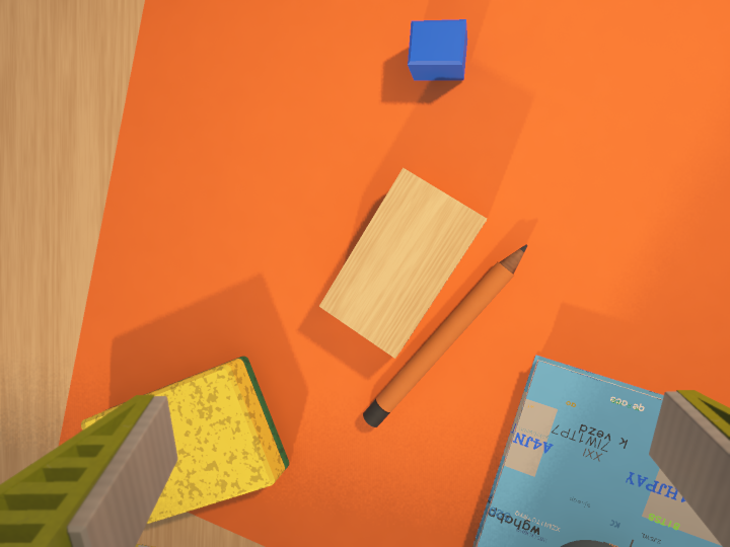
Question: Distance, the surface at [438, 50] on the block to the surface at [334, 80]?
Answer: 6.6 cm.

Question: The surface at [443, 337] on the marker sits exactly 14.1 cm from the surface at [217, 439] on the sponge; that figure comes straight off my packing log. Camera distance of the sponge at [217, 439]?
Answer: 27.3 cm.

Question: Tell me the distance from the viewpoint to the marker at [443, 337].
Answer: 25.3 cm.

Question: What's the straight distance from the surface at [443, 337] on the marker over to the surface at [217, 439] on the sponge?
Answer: 14.1 cm.

